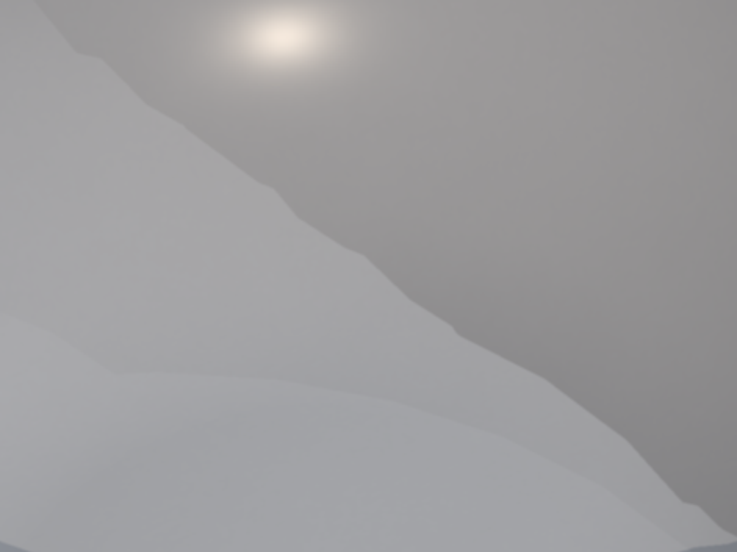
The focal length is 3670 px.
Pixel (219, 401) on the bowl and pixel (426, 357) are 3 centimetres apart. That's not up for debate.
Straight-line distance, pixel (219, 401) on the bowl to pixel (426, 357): 3 centimetres.
